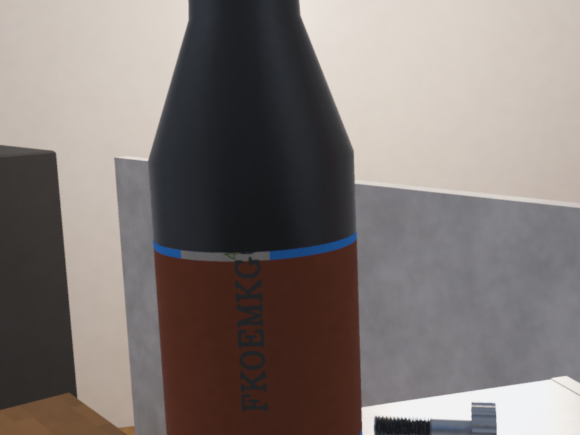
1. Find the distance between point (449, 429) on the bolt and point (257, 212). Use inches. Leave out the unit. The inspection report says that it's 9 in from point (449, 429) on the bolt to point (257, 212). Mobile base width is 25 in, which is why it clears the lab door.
9
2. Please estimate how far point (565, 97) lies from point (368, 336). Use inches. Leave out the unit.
139.8
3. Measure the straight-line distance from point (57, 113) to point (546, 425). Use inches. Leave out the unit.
144.4
